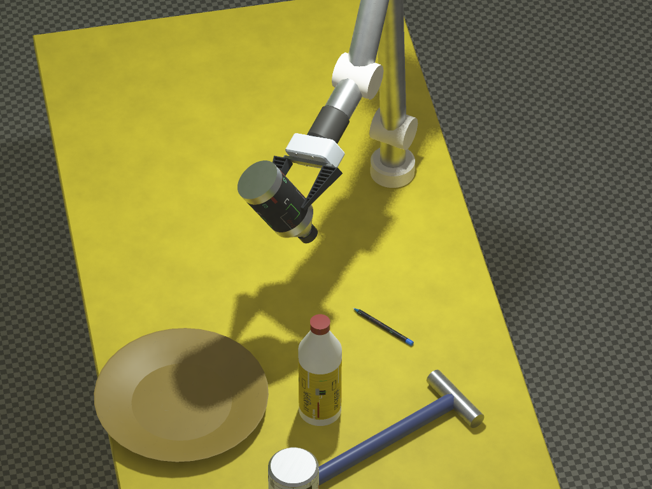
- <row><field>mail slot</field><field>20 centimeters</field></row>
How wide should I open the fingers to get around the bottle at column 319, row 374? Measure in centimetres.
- About 6 centimeters.
